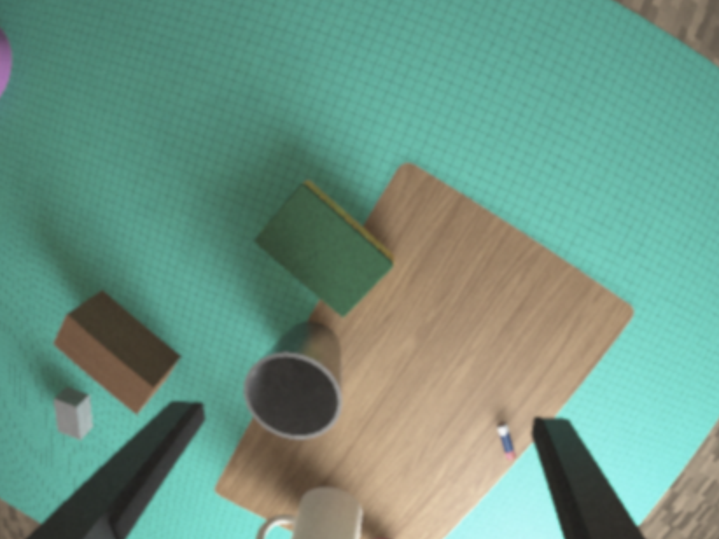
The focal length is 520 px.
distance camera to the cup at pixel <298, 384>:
0.46 meters
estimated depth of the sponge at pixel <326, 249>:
0.42 meters
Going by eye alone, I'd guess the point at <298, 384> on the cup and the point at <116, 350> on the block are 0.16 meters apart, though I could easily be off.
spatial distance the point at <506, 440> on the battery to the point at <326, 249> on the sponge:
0.26 meters
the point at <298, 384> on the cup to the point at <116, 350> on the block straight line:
0.17 meters
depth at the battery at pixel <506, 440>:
0.48 meters
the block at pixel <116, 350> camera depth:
0.43 meters
